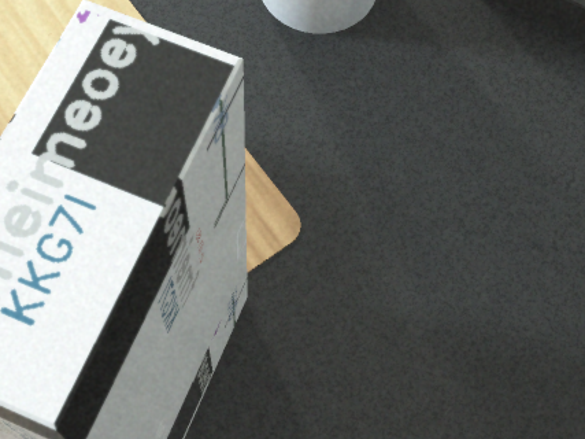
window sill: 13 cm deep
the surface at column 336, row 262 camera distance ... 37.1 cm.
